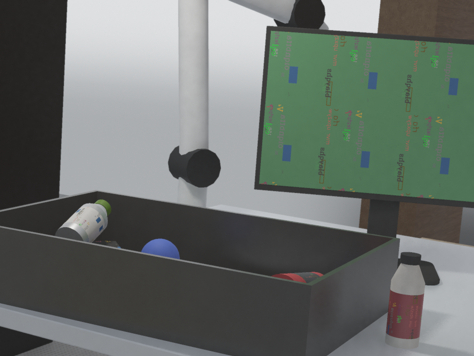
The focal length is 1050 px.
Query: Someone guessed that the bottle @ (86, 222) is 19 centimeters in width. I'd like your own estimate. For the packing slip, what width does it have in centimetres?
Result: 5
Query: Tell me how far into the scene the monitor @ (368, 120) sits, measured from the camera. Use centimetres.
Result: 198
